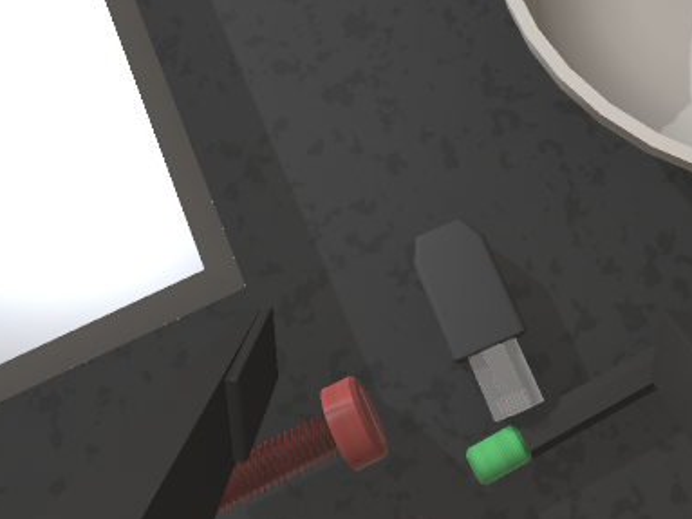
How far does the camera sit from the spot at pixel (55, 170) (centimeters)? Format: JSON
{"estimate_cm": 17.6}
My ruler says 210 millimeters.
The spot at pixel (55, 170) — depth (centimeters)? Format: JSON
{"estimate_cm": 21}
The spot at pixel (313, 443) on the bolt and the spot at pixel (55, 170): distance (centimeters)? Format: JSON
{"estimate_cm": 12}
